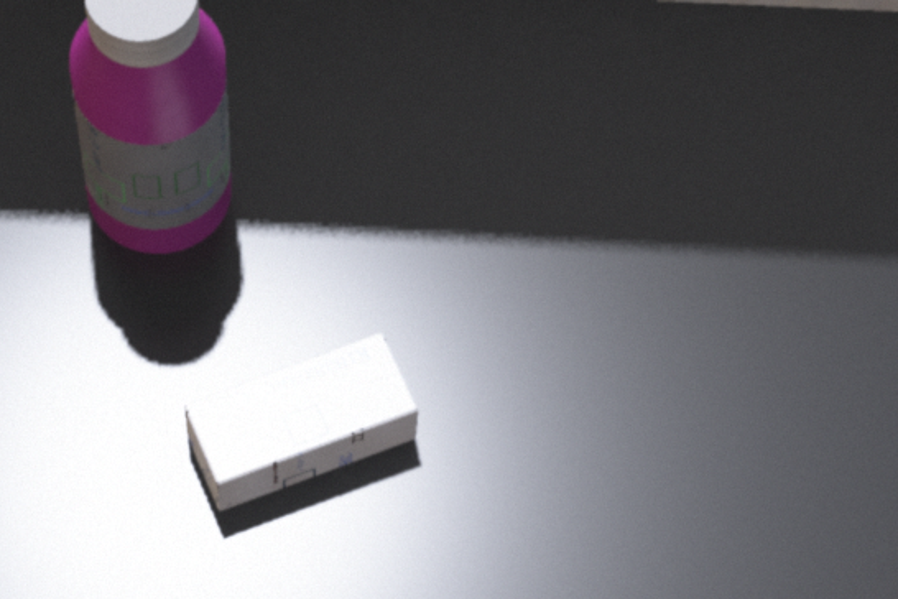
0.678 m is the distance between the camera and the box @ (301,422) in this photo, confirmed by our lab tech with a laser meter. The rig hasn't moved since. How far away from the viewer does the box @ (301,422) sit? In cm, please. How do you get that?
Distance from the camera ≈ 67.8 cm (from the question)
No estimate is needed, so the answer is 67.8 cm.
